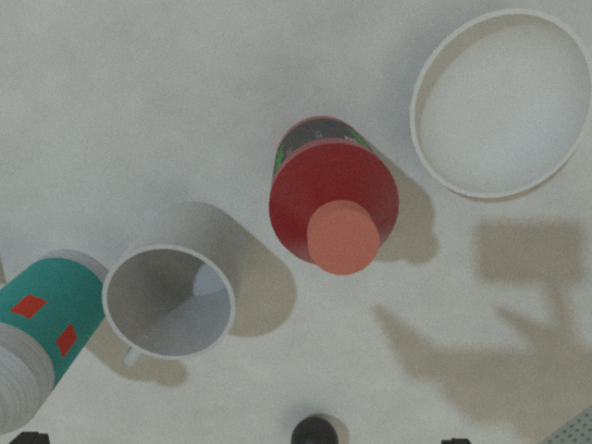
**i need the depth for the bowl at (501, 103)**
31.2 centimetres

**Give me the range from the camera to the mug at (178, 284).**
35.9 centimetres

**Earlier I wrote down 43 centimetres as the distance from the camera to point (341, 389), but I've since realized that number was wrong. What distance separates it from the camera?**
40.2 centimetres

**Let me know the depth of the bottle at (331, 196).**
20 centimetres

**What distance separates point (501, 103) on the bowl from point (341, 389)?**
27.2 centimetres

